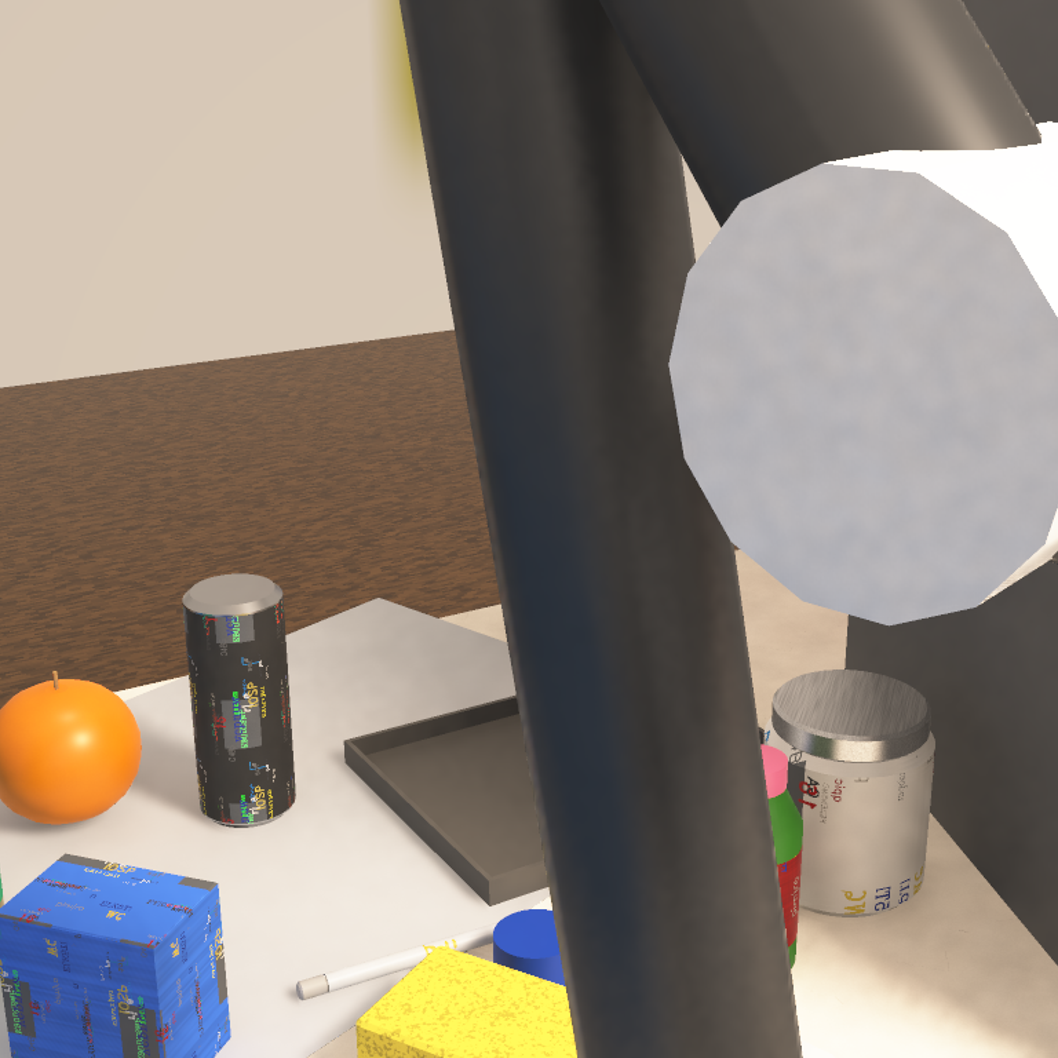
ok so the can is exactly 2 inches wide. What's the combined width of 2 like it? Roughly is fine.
4 inches.
